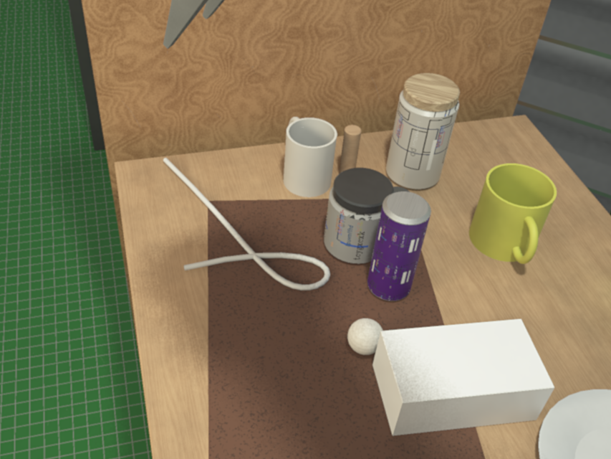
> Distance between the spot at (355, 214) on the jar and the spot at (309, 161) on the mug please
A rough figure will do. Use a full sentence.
Measured in 3D, the distance from the spot at (355, 214) on the jar to the spot at (309, 161) on the mug is 14 cm.
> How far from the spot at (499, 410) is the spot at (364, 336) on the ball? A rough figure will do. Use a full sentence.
A straight line from the spot at (364, 336) on the ball to the spot at (499, 410) would be 16 cm long.
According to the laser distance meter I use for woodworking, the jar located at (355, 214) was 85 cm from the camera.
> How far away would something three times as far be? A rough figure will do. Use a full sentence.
Going by the figure you gave, it's 255 cm.
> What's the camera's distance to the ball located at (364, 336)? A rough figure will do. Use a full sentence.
Along the camera's viewing axis, the ball located at (364, 336) is 78 cm out.
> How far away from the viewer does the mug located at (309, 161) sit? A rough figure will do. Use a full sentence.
The distance from the camera to the mug located at (309, 161) is 95 cm.
